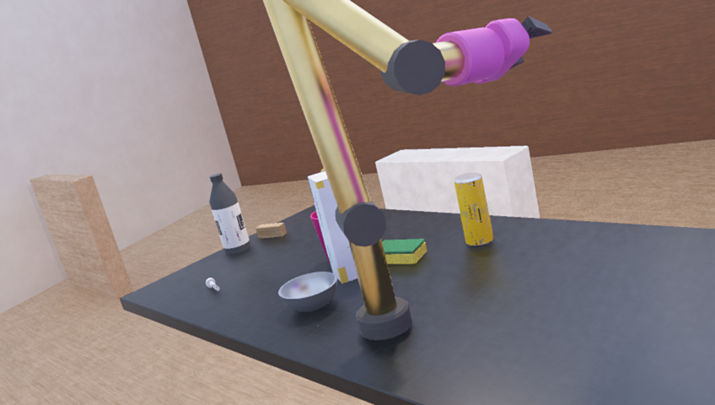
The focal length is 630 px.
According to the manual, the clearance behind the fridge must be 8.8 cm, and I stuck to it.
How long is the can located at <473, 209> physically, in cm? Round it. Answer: 14
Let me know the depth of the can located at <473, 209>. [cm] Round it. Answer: 116
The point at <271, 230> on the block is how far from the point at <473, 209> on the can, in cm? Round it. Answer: 58
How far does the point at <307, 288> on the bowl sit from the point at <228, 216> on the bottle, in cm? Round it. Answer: 42
